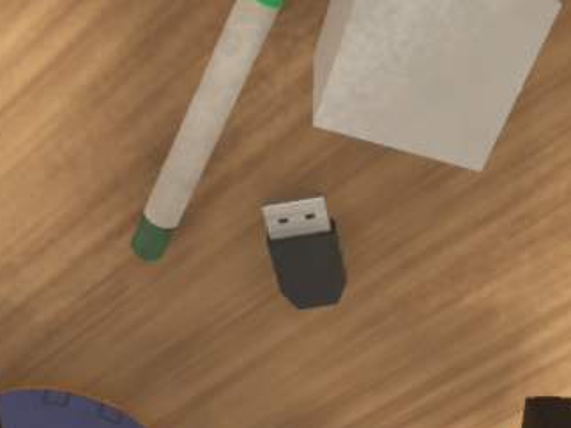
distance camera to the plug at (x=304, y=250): 195 millimeters
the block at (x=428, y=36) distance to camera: 142 millimeters
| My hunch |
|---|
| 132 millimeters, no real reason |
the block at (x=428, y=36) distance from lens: 142 millimeters
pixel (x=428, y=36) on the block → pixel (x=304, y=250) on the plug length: 67 millimeters
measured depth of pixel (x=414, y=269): 207 millimeters
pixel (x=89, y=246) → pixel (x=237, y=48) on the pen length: 67 millimeters
